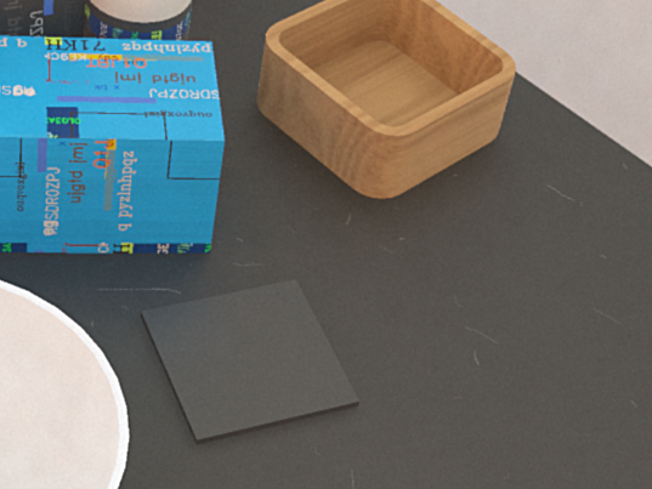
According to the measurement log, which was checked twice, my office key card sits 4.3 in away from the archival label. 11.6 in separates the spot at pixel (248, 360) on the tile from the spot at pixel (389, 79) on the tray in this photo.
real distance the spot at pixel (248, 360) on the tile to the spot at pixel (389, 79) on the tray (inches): 11.6
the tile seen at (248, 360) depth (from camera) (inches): 40.1
